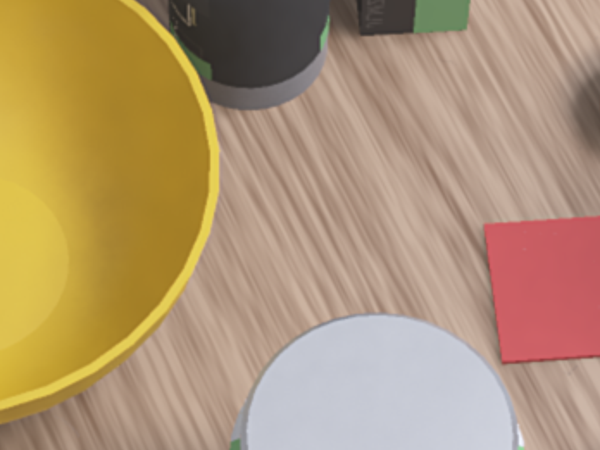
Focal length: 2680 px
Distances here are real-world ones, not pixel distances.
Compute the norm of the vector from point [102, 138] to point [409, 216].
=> approx 11.2cm
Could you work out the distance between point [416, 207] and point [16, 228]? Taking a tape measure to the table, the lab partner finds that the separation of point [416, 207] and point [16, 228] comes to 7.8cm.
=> From what you told me, 7.8cm.
